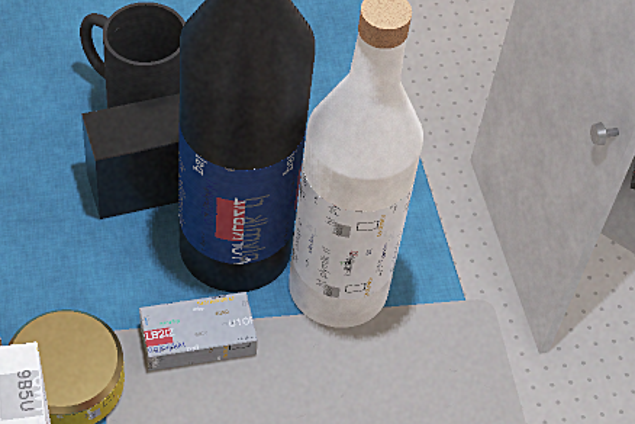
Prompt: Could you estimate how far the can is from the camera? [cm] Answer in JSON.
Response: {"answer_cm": 98.1}

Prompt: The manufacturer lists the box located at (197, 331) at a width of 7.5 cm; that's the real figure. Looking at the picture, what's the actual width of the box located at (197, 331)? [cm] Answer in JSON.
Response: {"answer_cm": 7.5}

